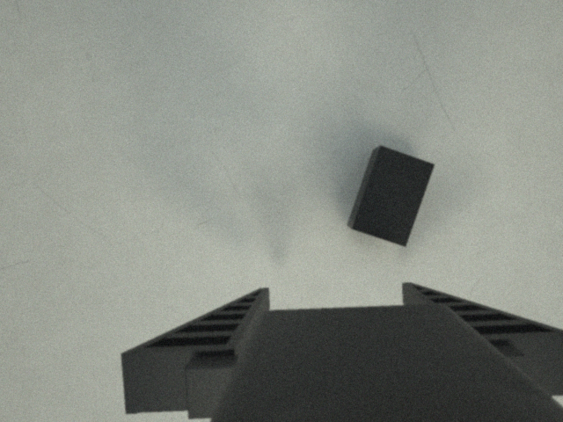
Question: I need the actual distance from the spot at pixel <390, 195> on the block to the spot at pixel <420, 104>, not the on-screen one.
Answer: 6.2 cm

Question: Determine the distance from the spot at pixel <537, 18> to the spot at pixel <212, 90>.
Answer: 19.8 cm

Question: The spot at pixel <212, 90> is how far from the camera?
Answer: 18.9 cm

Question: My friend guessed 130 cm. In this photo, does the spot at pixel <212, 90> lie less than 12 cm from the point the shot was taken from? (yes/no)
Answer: no

